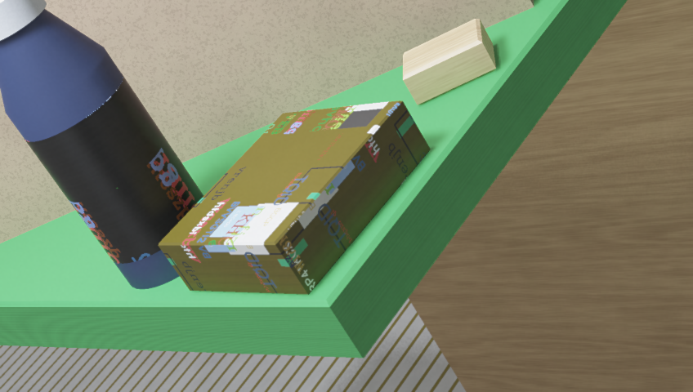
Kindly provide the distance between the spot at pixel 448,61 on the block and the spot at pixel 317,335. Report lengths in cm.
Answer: Approximately 14.3 cm.
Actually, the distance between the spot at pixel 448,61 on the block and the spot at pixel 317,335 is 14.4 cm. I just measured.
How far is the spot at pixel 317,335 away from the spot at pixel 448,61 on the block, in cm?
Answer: 14.4 cm.
